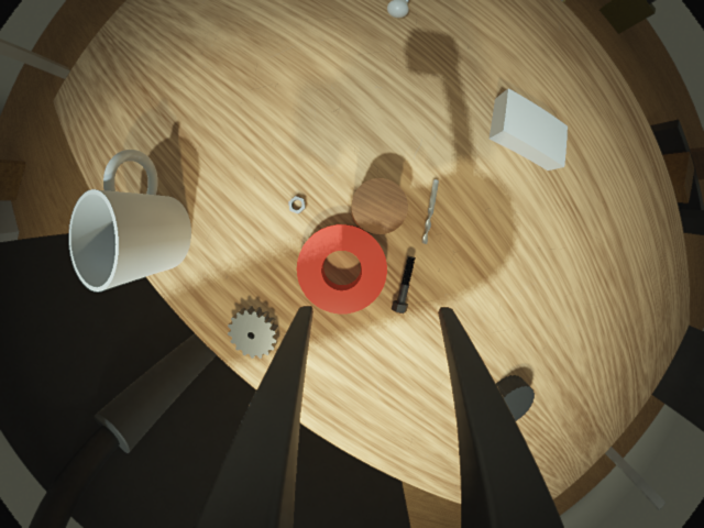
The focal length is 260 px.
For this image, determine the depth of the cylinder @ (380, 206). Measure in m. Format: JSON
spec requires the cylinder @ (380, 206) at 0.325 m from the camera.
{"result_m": 0.165}

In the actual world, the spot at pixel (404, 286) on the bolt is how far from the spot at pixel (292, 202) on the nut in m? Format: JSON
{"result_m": 0.116}

